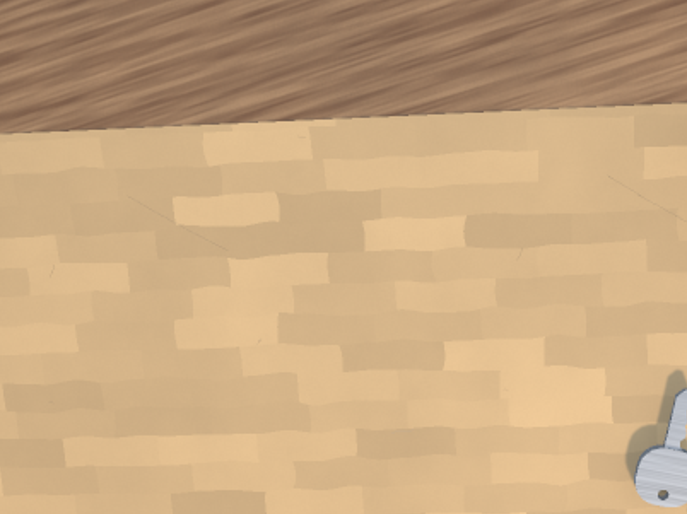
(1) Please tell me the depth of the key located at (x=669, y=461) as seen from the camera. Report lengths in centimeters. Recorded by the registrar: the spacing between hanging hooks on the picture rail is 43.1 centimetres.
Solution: About 34.2 centimetres.
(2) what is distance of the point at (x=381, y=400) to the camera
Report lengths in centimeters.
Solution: About 35.8 centimetres.
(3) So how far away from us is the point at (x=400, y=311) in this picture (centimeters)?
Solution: About 35.1 centimetres.
